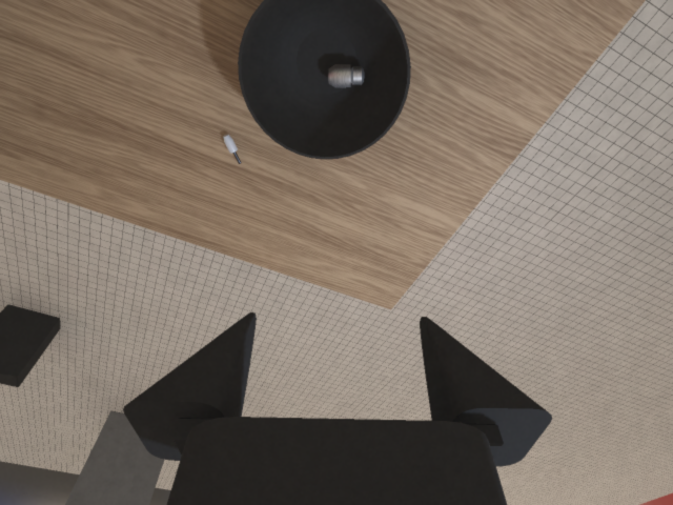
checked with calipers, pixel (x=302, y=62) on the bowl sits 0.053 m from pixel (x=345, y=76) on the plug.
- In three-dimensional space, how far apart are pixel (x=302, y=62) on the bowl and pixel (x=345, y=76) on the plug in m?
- 0.053 m
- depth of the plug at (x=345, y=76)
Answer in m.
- 0.4 m
